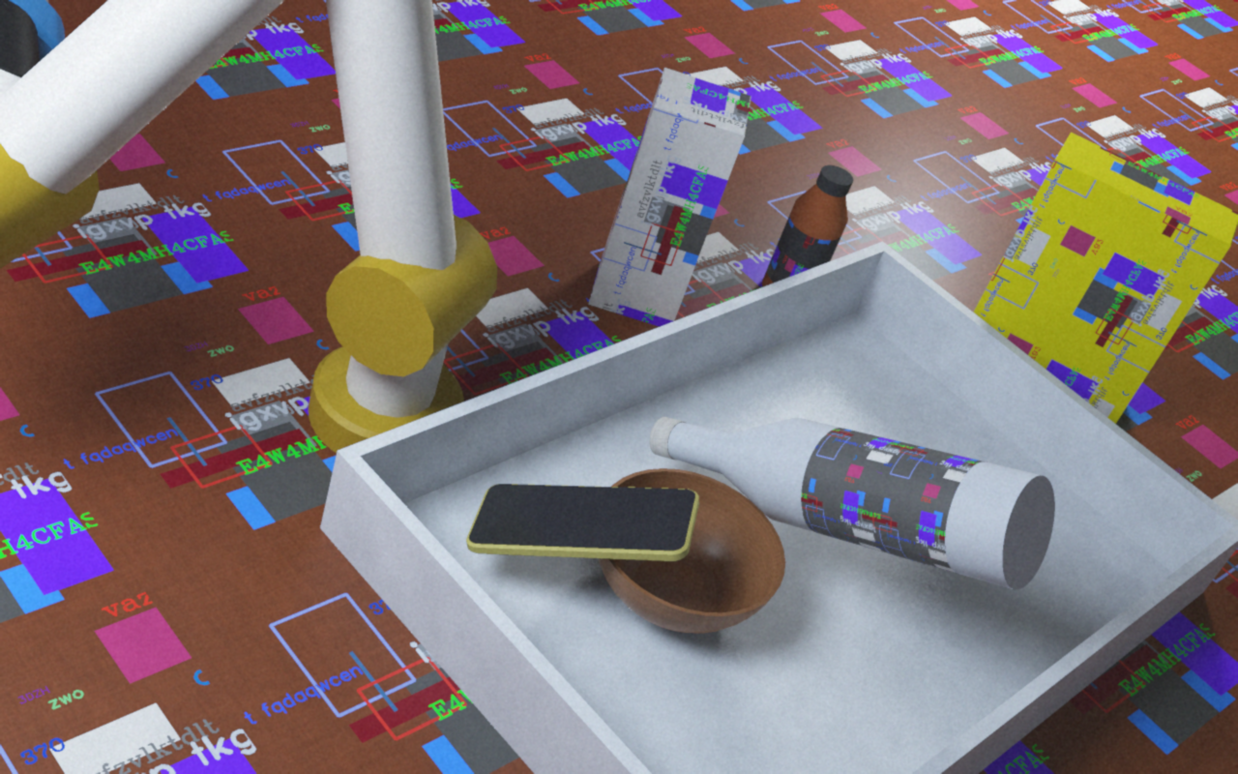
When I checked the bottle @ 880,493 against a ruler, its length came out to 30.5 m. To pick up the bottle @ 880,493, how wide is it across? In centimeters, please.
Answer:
Roughly 7.4 centimetres
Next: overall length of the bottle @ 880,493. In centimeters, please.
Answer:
It looks closer to 30.5 centimetres, so I'd double-check that 30.5 m.
